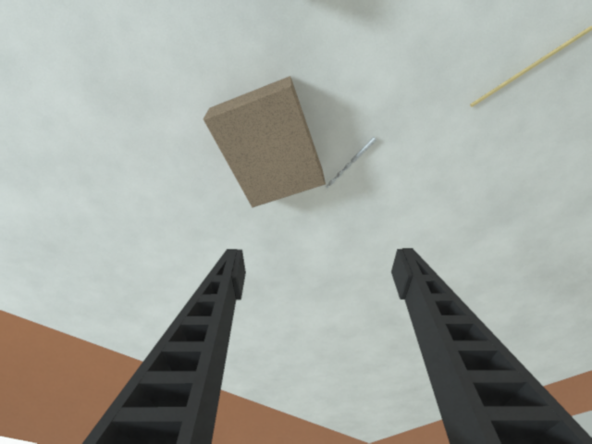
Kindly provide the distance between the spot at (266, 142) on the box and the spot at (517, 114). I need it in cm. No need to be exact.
Looks like 20 centimeters.
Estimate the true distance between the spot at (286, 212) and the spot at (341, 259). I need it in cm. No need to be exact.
approx 9 centimeters
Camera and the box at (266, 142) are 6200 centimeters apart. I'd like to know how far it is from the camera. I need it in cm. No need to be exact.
It looks closer to 23 centimeters, so I'd double-check that 6200 centimeters.
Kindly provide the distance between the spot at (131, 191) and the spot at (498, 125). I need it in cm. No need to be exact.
About 32 centimeters apart.
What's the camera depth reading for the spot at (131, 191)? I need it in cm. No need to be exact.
28 centimeters, roughly.
